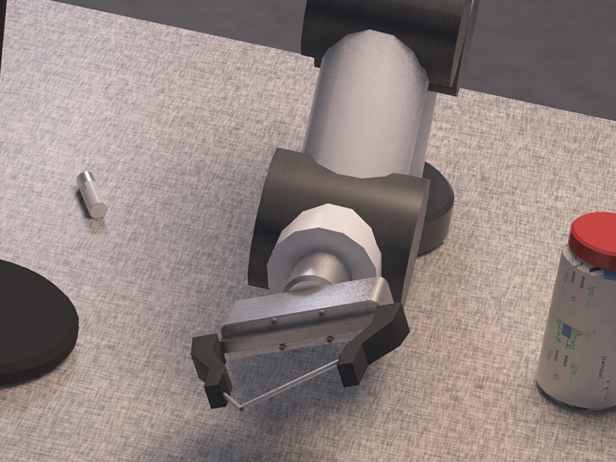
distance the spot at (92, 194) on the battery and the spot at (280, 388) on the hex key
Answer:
0.43 m
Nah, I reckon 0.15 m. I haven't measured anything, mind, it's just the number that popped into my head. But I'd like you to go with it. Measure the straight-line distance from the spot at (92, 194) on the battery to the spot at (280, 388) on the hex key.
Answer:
0.43 m
